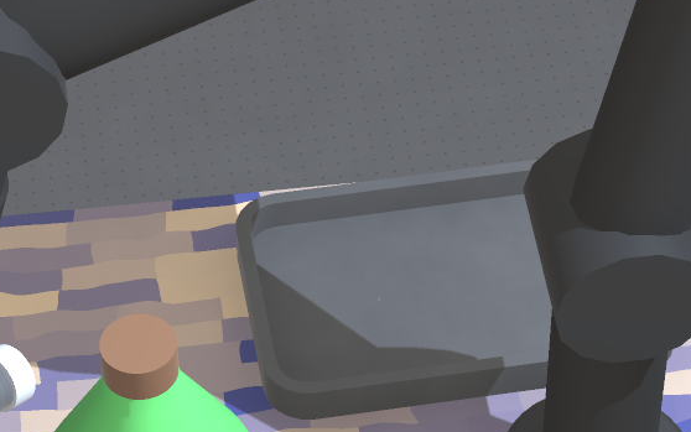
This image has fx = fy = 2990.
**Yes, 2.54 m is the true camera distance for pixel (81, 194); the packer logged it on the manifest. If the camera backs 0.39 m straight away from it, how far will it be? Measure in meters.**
2.93

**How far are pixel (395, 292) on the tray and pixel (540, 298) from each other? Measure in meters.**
0.08

